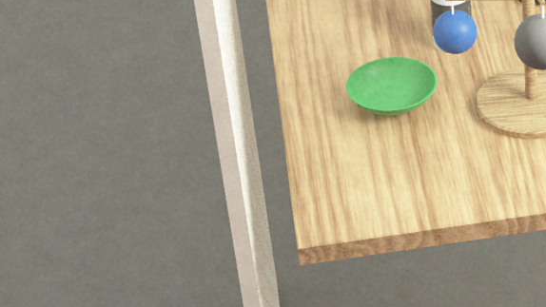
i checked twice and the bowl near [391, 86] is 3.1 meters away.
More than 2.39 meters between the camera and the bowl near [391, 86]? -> yes
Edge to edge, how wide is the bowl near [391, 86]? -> around 0.16 meters
